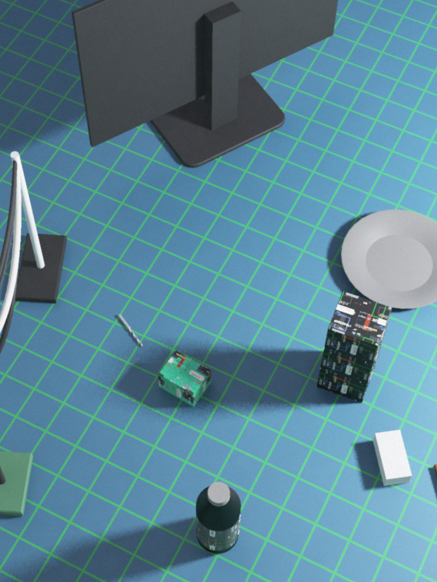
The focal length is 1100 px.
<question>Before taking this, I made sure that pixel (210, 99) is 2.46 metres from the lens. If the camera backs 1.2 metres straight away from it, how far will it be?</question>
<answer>It works out to 3.66 metres.</answer>
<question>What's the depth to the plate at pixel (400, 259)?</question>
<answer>Depth: 2.37 metres.</answer>
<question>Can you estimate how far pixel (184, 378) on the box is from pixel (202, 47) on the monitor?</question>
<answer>I get 0.72 metres.</answer>
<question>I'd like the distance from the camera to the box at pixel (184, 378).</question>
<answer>2.16 metres.</answer>
